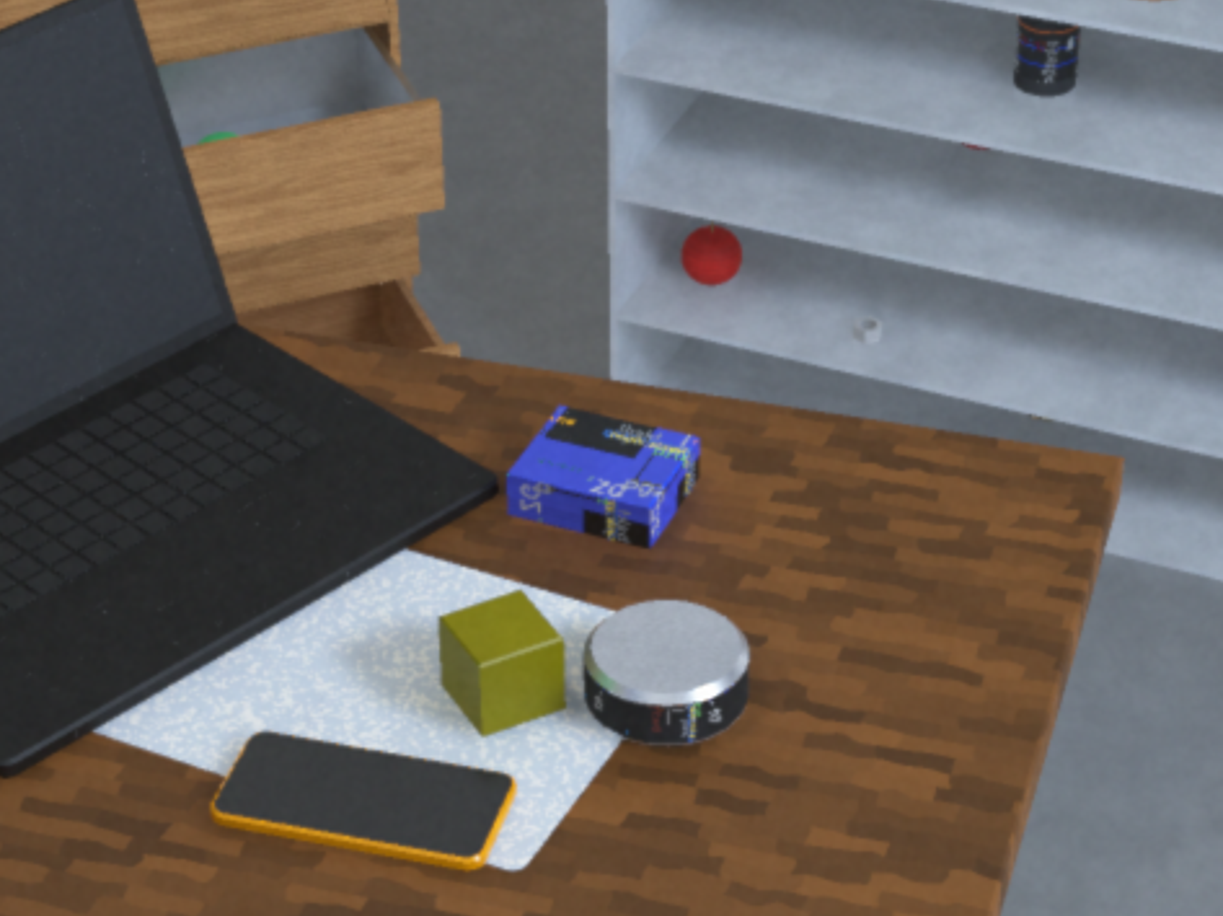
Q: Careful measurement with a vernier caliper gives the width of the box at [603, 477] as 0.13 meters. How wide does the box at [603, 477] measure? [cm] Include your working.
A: Physical span ≈ 13.0 cm (from the question)
There's nothing to calculate: the width is 13.0 cm.
